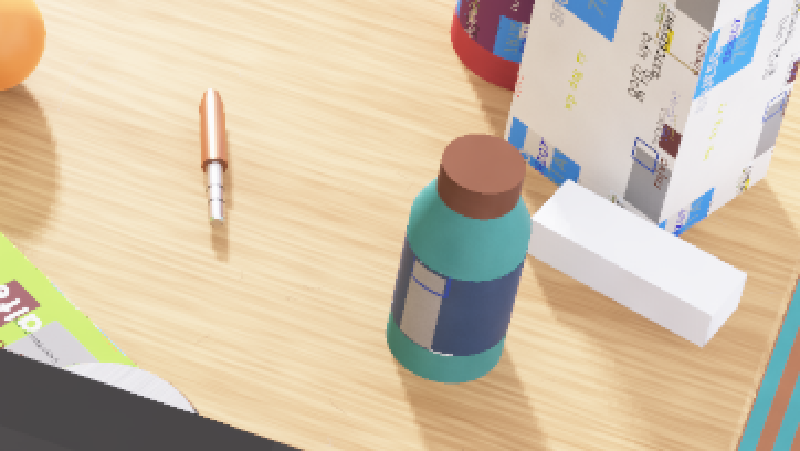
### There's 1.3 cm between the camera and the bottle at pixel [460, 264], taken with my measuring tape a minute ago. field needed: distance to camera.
That 1.3 cm doesn't fit this picture. I'd estimate 1.33 metres.

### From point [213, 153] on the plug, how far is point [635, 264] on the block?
~0.17 metres

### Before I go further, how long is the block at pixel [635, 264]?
~0.08 metres

